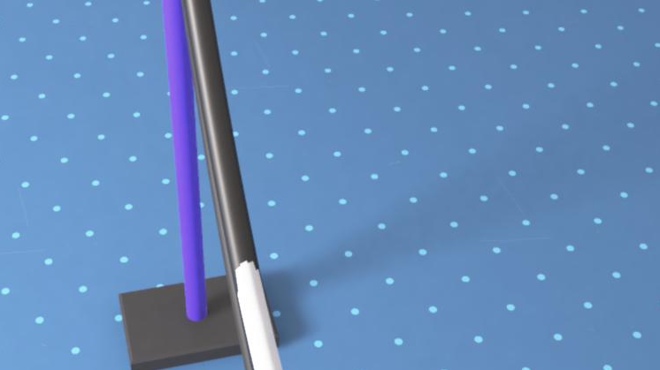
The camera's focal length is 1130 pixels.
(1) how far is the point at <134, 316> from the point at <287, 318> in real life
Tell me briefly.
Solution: 104 millimetres
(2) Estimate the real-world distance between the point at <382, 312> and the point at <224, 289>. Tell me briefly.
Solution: About 111 millimetres apart.
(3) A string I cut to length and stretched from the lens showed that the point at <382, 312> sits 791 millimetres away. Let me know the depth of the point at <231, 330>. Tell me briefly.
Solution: That's 755 millimetres.
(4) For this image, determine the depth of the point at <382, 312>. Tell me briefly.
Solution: 791 millimetres, going by the figure you gave.
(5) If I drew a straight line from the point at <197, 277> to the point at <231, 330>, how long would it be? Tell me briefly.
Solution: Straight line: 48 millimetres.
